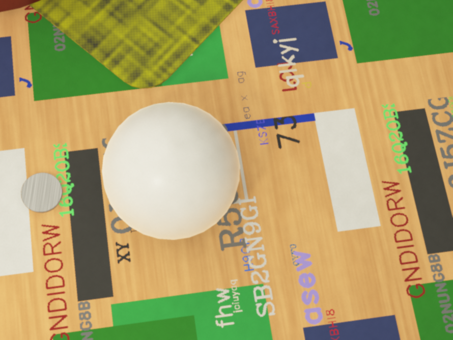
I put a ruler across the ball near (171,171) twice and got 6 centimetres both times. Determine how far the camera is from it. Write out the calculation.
Real size = 6.0 cm, as given
Edges: (105, 151), (236, 190)
Size in pixels = sqrt((236 - 105)^2 + (190 - 151)^2) = 137 px
Focal length ≈ 810 px
Distance from the camera = focal length * real size / size in pixels = 810 * 6.0 / 137 = 35.5 cm
